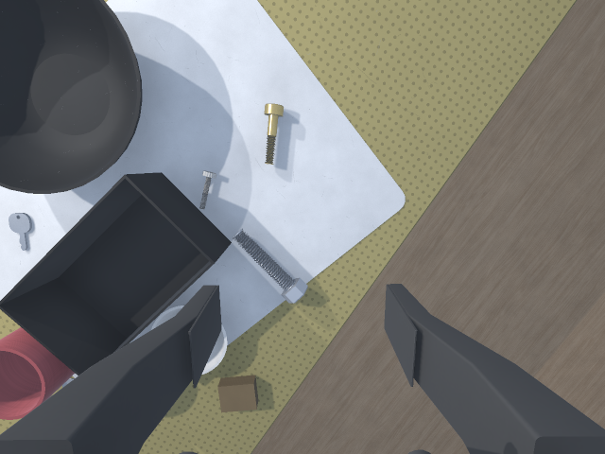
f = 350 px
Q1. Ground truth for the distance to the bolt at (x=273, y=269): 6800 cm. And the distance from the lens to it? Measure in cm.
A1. About 36.8 cm, going by the photo. Is 6800 cm a typo?

